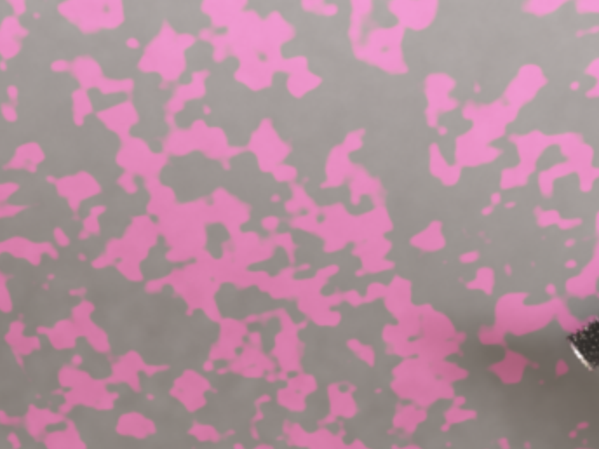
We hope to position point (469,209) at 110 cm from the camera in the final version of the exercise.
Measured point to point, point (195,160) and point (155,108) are 1 cm apart.
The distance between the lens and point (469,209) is 16 cm.
